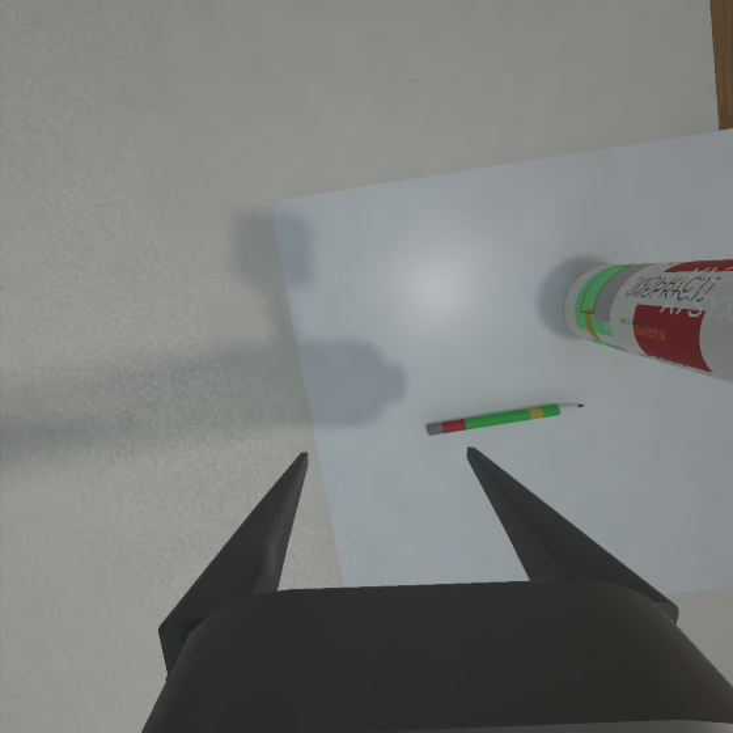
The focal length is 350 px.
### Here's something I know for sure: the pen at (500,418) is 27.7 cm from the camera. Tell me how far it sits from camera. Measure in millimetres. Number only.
277

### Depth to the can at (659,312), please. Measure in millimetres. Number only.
173

